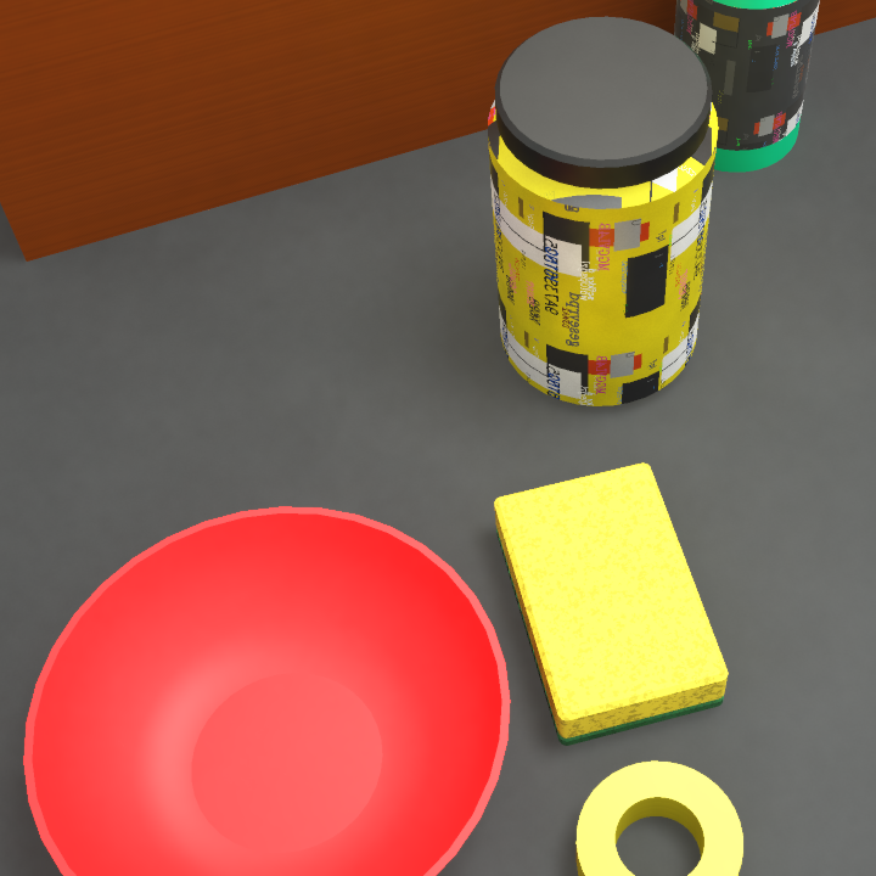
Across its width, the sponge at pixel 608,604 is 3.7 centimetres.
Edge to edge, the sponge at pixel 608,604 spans 3.7 centimetres.
